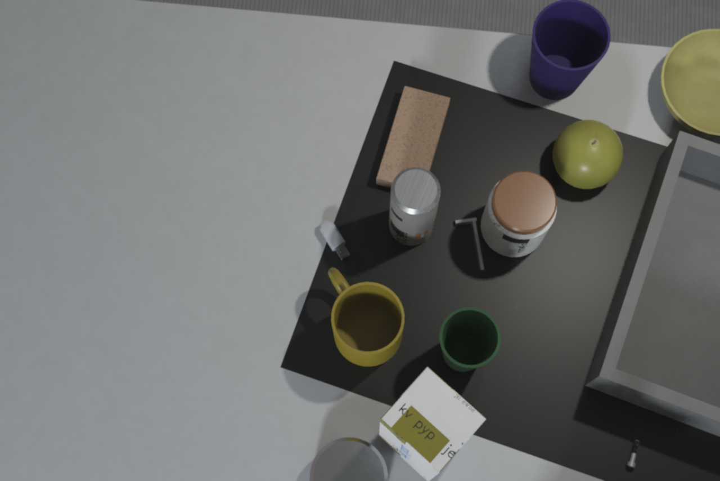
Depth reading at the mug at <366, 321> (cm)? 118.3cm.
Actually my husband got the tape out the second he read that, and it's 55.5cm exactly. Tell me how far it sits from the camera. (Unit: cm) 55.5cm.
